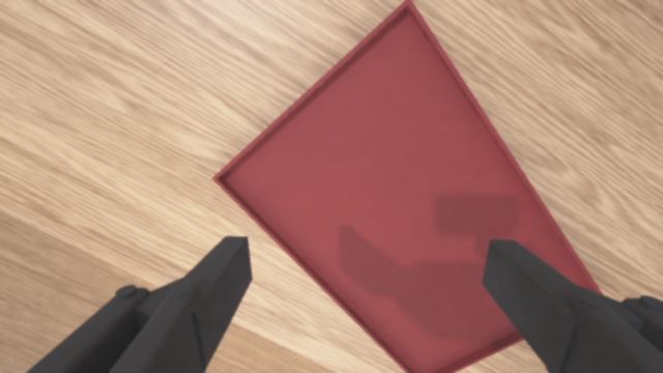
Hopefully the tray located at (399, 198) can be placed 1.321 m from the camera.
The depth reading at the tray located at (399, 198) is 0.209 m.
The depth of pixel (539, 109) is 0.185 m.
